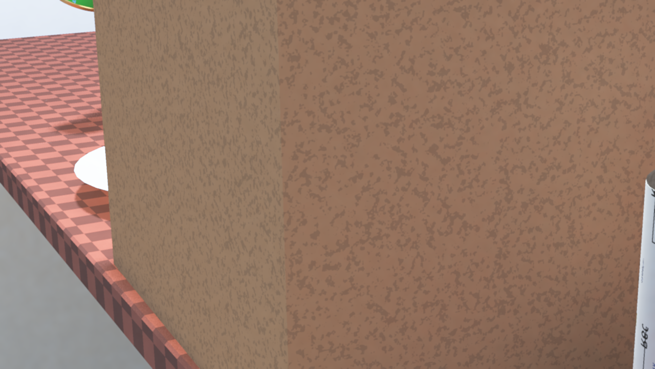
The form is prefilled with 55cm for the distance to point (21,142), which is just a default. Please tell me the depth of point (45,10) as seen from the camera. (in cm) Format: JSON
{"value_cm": 172.7}
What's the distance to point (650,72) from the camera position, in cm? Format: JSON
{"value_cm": 49.9}
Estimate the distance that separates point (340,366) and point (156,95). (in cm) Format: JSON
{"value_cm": 19.4}
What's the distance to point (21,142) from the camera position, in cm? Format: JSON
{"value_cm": 106}
